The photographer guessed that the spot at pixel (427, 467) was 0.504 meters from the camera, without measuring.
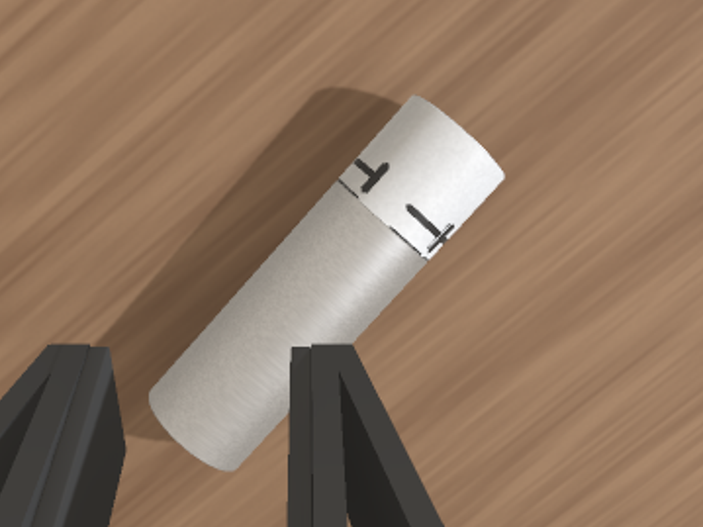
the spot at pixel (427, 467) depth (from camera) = 0.175 meters
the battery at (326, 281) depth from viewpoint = 0.141 meters
